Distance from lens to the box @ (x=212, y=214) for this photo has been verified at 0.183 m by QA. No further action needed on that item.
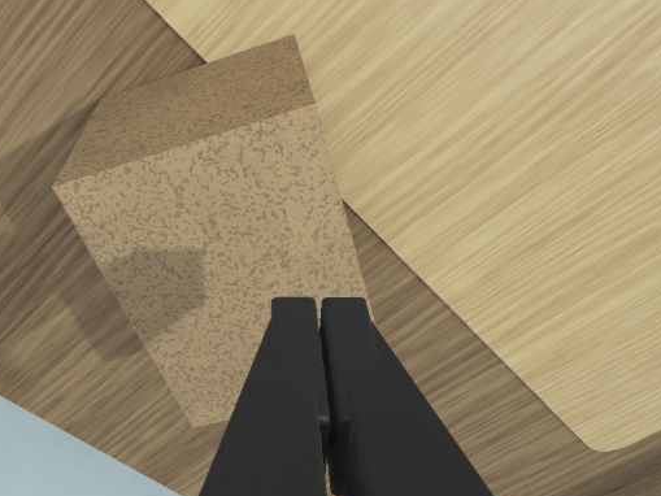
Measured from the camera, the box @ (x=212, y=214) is 0.183 m away.
